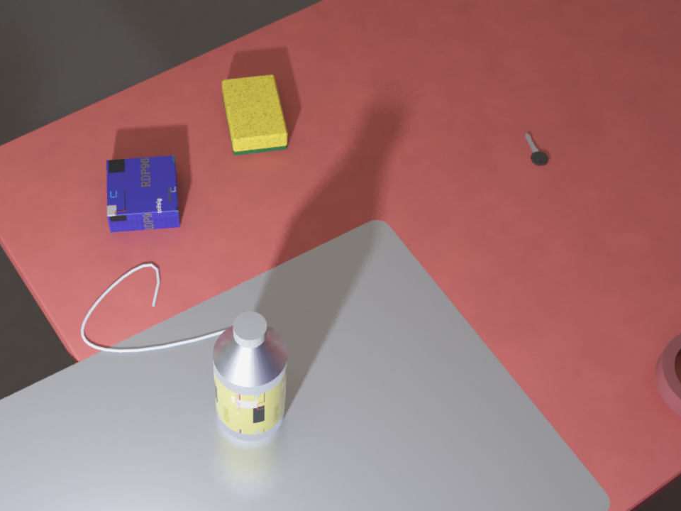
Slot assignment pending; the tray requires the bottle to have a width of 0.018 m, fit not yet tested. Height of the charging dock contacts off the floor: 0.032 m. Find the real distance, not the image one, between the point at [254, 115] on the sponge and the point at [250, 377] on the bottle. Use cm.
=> That's roughly 41.4 centimeters.
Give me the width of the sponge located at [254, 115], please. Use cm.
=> Around 6.7 centimeters across.
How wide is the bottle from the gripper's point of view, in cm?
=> Close to 6.6 centimeters.
